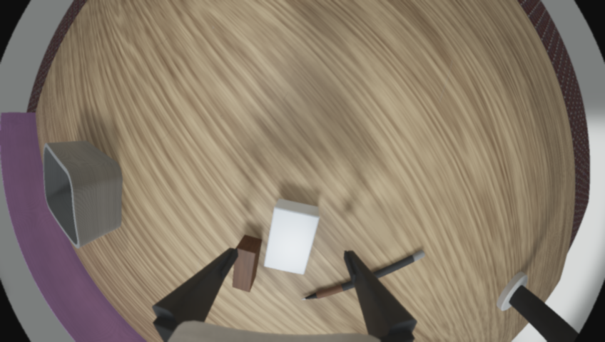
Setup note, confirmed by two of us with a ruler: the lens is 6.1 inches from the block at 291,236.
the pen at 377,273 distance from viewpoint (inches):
7.1
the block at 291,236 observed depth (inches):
6.1
